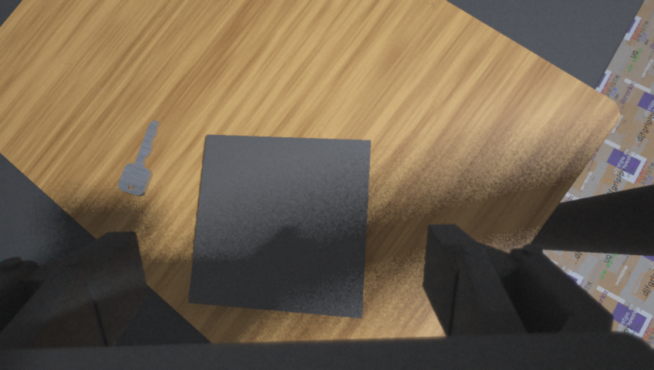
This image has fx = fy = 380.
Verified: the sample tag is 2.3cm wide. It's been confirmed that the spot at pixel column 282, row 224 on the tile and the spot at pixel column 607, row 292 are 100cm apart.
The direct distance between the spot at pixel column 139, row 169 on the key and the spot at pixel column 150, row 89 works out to 6cm.
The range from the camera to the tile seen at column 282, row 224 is 24cm.
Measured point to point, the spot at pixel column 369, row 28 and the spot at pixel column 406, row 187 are 11cm apart.
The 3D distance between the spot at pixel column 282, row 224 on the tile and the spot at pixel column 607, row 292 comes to 100cm.
